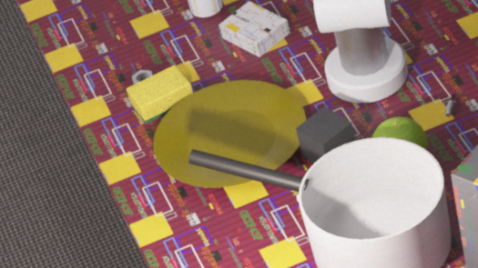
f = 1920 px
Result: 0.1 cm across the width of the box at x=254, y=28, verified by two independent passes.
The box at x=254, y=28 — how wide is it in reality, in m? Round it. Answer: 0.1 cm can't be right. It looks like about 0.1 m.
